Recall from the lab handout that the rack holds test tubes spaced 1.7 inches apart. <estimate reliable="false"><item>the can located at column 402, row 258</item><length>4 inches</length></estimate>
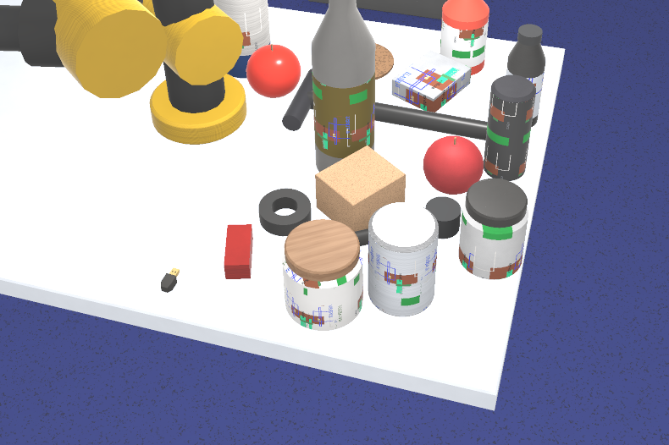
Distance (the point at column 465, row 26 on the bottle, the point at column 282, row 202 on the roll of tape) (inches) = 15
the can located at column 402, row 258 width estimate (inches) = 3
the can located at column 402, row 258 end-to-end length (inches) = 5
